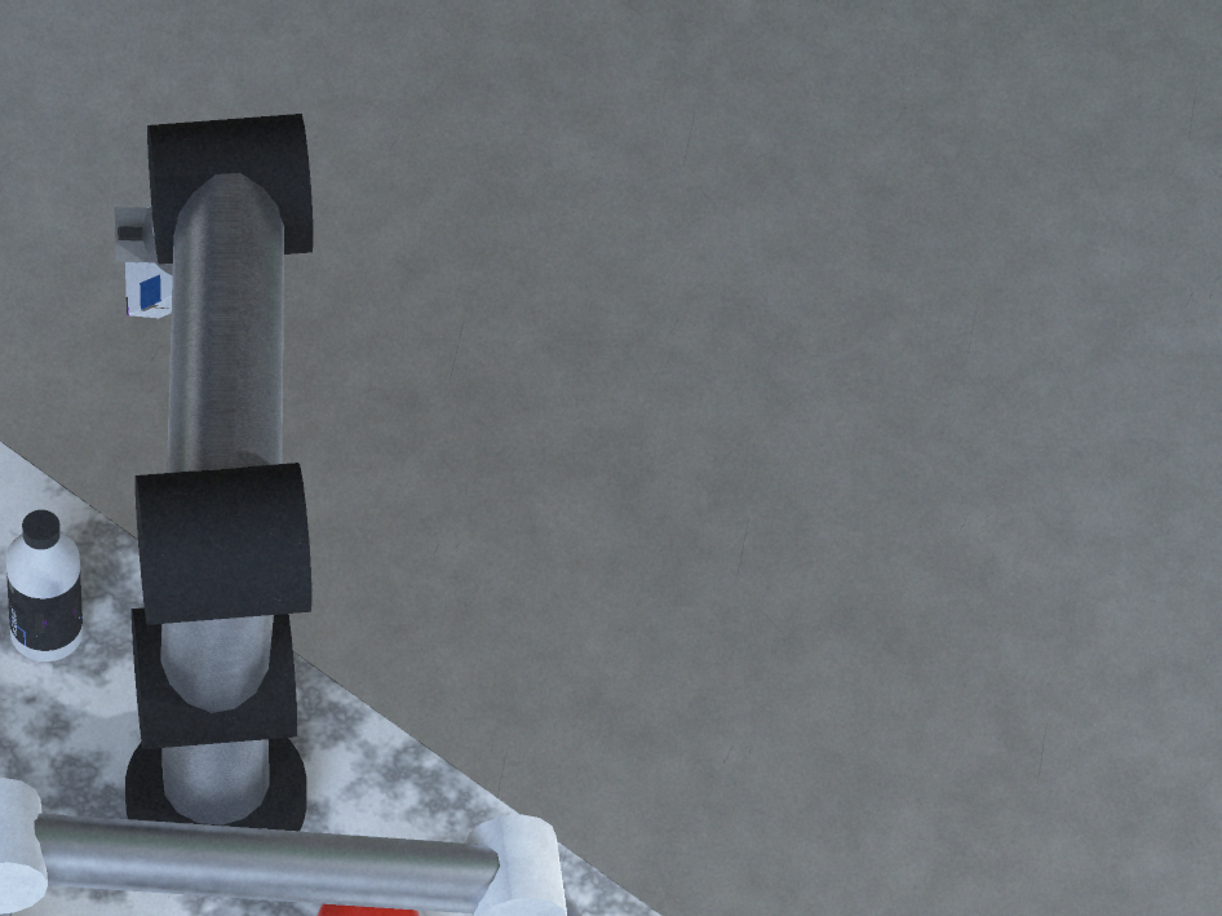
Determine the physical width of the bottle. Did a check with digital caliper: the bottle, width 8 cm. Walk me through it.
True size ≈ 8.0 cm (as stated)
There's nothing to calculate: the width is 8.0 cm.
